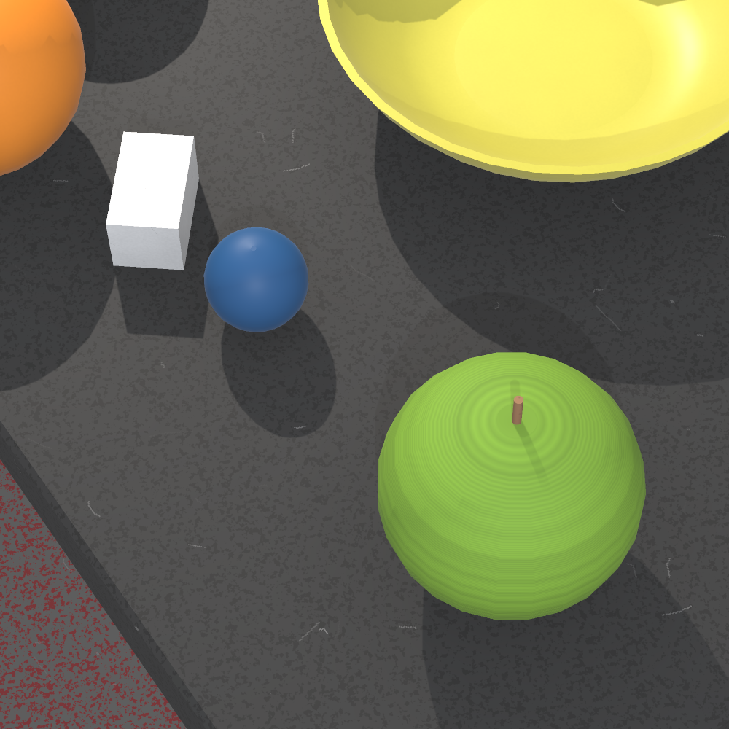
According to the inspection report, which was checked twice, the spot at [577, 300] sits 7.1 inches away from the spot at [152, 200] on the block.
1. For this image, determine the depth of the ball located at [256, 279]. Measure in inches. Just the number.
33.1
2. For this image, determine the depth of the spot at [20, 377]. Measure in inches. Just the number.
33.9
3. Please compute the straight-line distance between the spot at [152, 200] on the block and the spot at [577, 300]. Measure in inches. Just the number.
7.1
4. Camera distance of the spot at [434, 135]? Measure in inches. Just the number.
33.9
